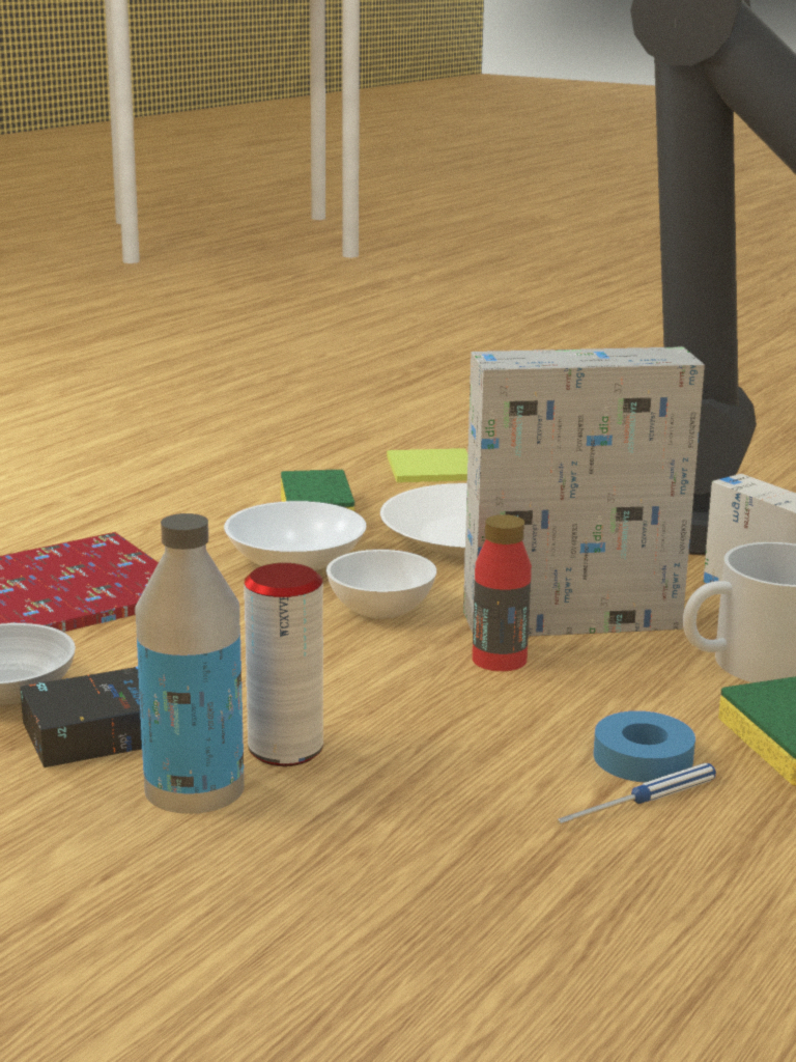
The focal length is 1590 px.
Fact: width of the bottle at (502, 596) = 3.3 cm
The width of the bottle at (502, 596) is 3.3 cm.
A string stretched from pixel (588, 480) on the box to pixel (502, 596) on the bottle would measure 9.3 cm.
